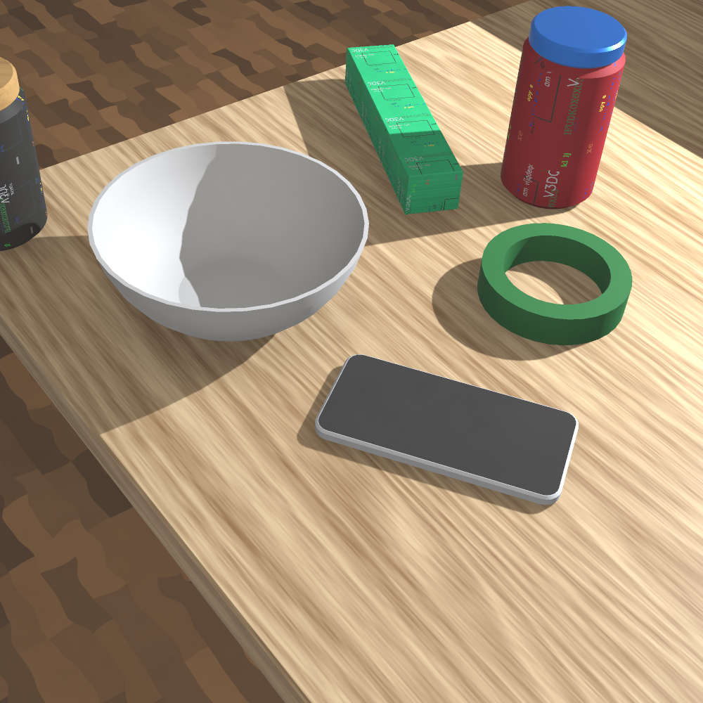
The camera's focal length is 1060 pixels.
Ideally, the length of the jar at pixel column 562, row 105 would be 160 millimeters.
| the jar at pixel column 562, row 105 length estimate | 150 millimeters. |
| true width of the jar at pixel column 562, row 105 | 73 millimeters. |
